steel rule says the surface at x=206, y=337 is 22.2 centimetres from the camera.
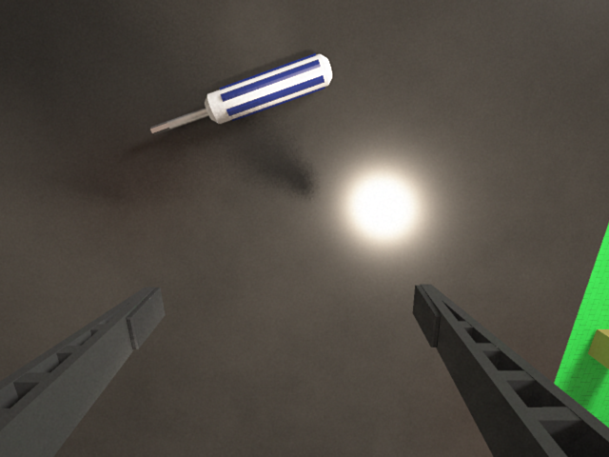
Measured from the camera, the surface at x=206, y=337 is 22.2 centimetres away.
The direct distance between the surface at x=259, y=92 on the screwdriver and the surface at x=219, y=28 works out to 4.2 centimetres.
